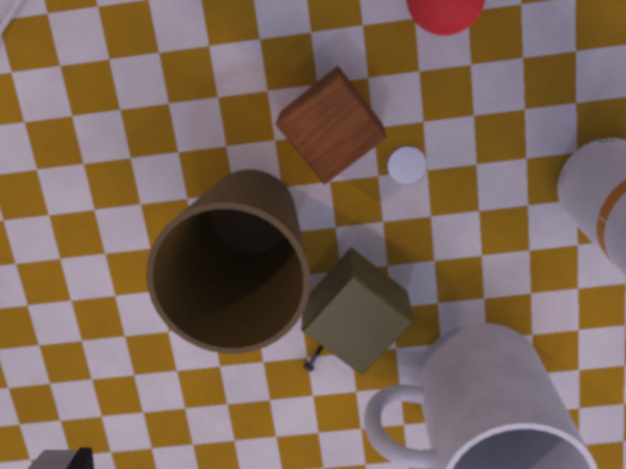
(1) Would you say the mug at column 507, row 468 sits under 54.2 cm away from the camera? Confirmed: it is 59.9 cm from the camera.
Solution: No.
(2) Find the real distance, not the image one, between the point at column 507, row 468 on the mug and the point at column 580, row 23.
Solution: 34.4 cm.
